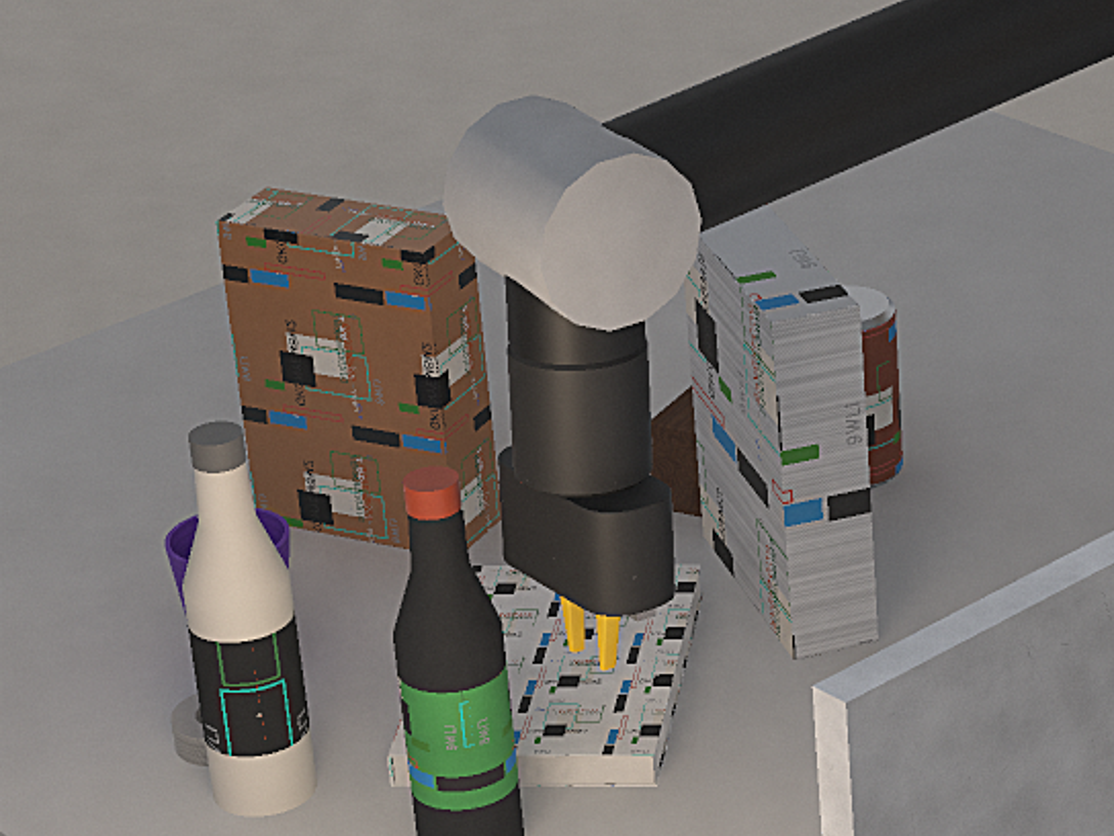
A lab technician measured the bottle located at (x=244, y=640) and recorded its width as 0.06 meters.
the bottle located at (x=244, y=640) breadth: 0.06 meters
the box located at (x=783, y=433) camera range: 2.4 meters
